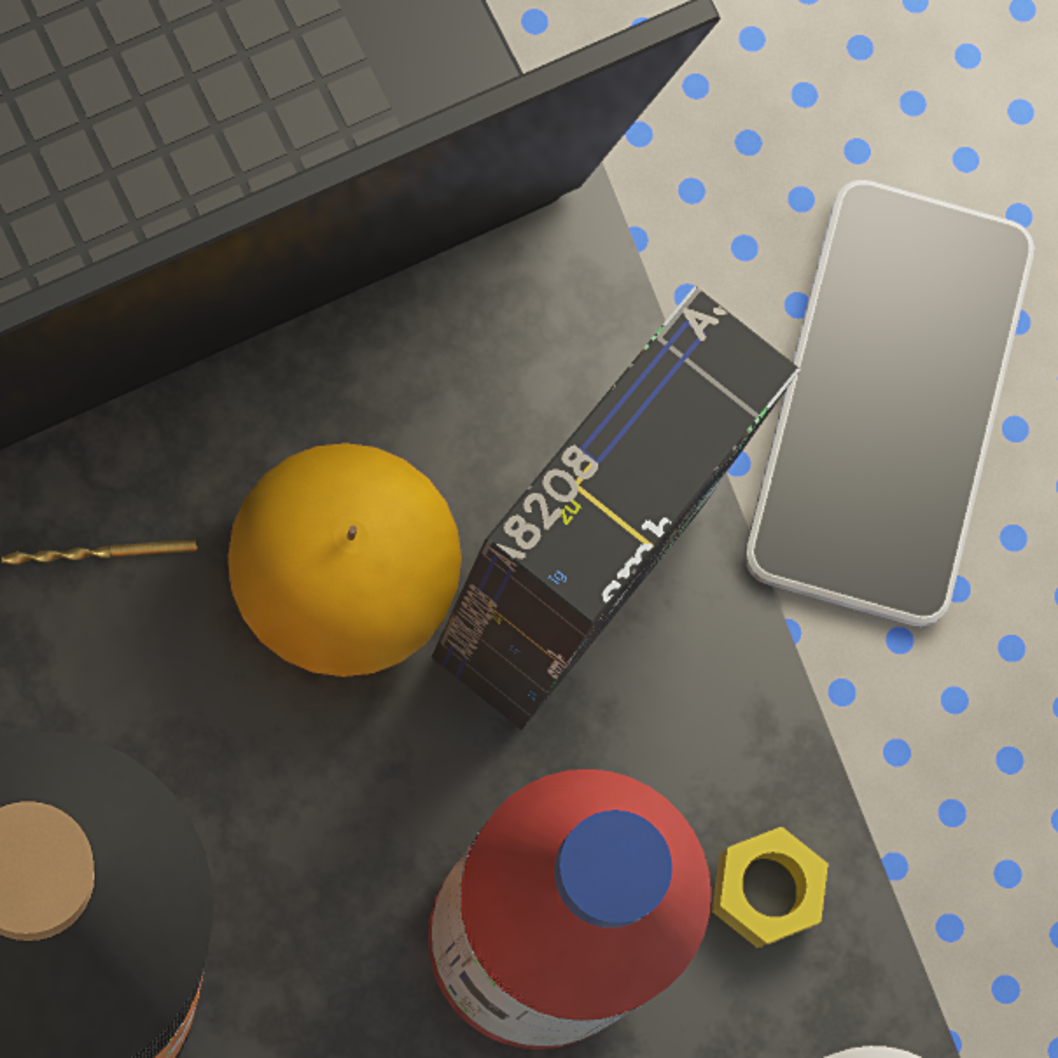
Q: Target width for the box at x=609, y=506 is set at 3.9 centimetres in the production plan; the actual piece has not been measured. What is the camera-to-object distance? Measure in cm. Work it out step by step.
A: Real span ≈ 4.0 cm
Edges: (551, 460), (664, 552)
Apparent span = √((664 − 551)² + (552 − 460)²) = 146 px
Focal length ≈ 3530 px
Depth = focal length × real span ÷ apparent span = 3530 × 4.0 ÷ 146 = 96.7 cm
